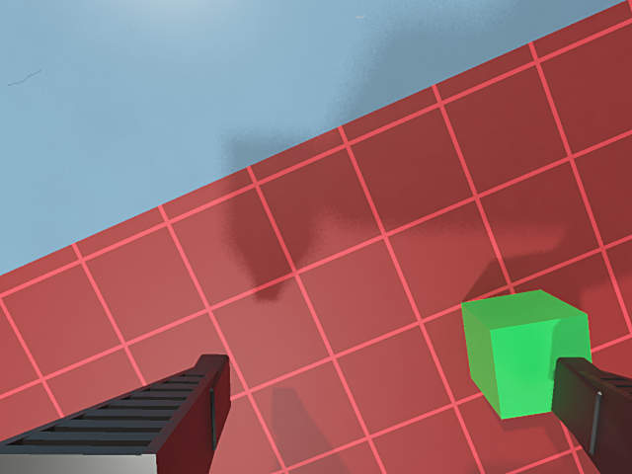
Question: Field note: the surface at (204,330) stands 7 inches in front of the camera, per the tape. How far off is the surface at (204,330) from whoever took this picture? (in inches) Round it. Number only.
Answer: 7

